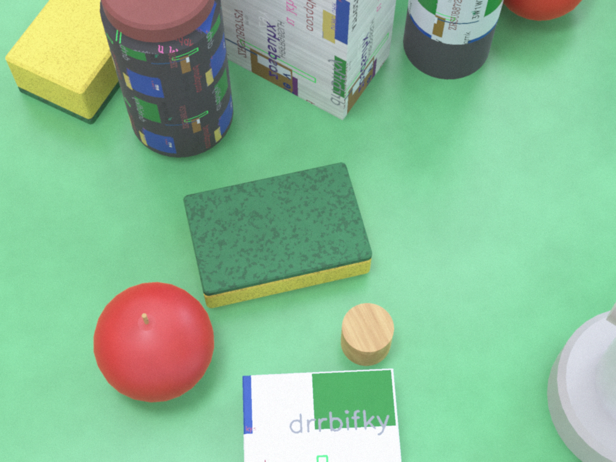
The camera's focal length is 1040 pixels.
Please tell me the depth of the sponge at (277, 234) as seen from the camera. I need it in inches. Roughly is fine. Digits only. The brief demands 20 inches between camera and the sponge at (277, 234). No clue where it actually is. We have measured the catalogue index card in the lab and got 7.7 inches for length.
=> 25
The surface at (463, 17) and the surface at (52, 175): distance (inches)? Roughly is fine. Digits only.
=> 11
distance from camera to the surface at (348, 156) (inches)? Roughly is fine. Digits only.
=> 27
